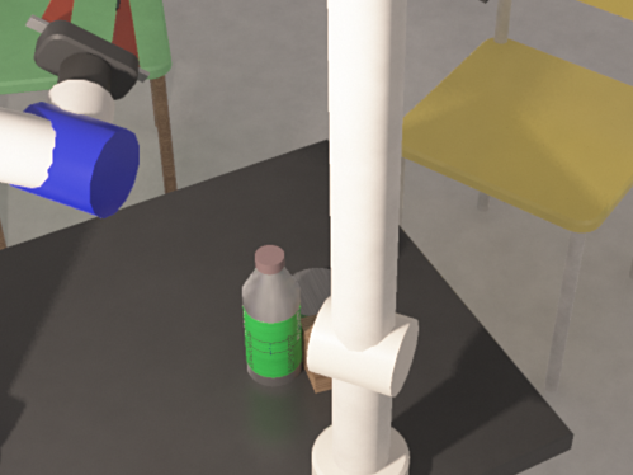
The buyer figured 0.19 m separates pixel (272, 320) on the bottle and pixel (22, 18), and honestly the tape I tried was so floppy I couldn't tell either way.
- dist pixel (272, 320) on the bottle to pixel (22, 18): 1.606 m
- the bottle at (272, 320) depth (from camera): 1.4 m
